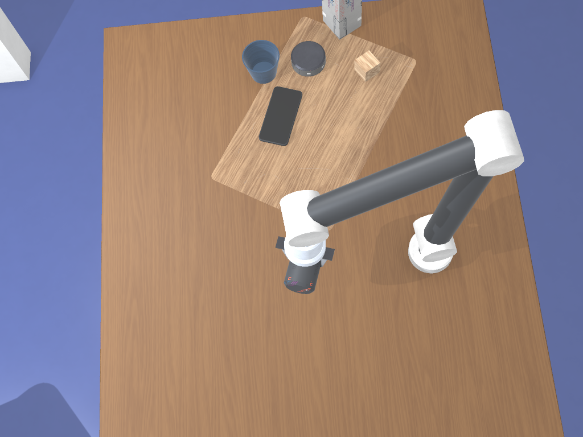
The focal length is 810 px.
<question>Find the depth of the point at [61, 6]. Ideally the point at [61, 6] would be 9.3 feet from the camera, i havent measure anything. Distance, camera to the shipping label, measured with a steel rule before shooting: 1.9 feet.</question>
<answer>9.8 feet</answer>
